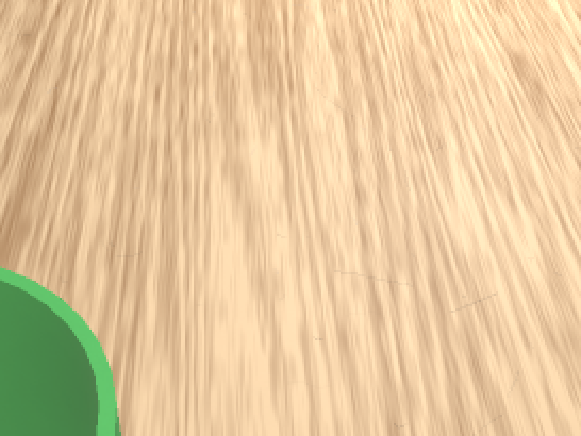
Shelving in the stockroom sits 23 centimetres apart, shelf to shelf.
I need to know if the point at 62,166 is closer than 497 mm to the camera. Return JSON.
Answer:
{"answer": true}
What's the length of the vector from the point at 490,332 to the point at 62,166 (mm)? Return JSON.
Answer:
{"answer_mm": 196}
